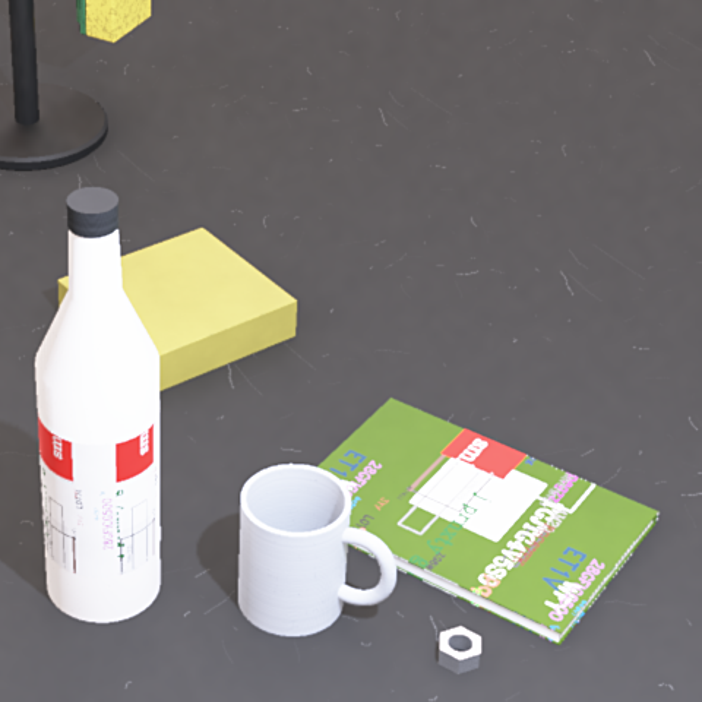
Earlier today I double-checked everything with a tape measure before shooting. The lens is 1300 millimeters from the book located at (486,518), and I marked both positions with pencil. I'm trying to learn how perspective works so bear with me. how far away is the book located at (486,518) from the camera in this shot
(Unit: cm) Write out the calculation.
Distance ≈ 130.0 cm (from the question)
Answer: 130.0 cm
